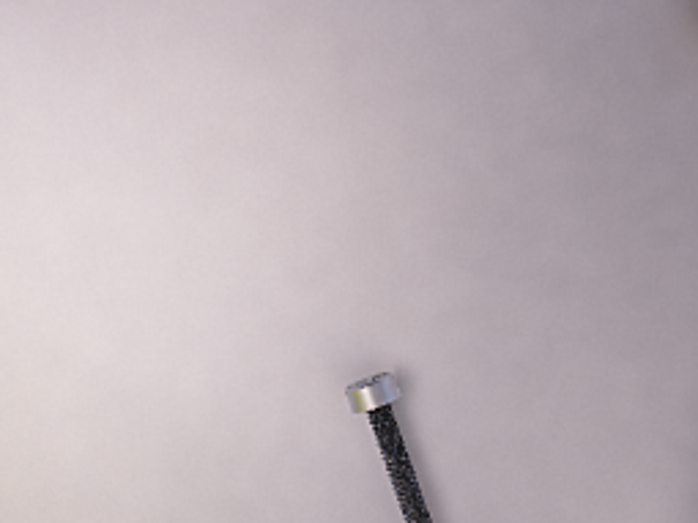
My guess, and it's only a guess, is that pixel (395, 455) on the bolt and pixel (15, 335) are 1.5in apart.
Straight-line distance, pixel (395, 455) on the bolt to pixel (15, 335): 3.5in.
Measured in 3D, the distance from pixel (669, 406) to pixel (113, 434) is 4.9in.
